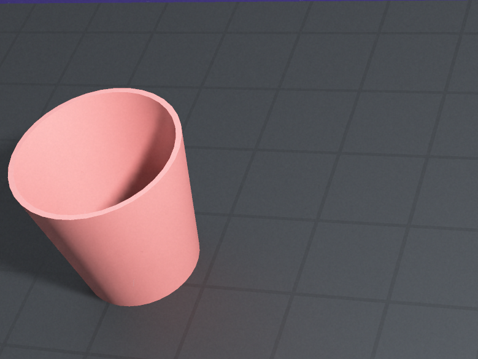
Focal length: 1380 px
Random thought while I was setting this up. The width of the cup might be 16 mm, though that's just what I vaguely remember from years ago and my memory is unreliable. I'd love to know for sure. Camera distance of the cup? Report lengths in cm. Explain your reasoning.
Real size ≈ 11.0 cm
Edges: (56, 107), (192, 271)
Apparent size = sqrt((192 - 56)^2 + (271 - 107)^2) = 213 px
Distance = focal length * real size / apparent size = 1380 * 11.0 / 213 = 71.3 cm
